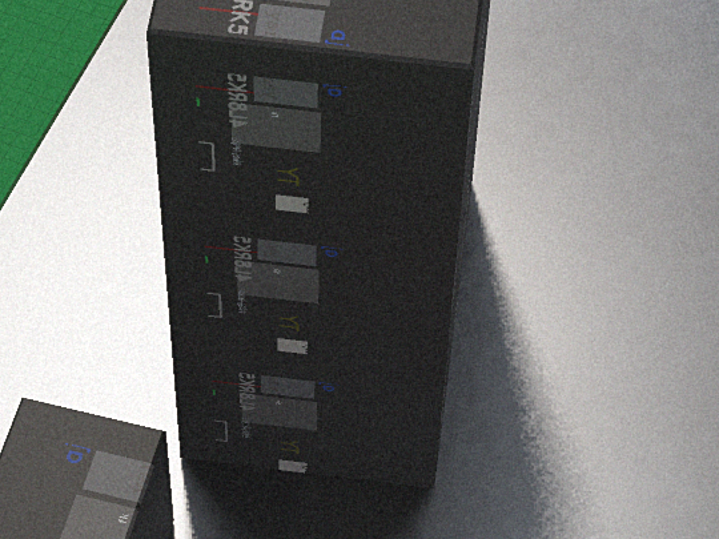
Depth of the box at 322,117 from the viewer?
20in
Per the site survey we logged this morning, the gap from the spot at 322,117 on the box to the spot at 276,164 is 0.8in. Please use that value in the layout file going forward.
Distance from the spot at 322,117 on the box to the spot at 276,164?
0.8in
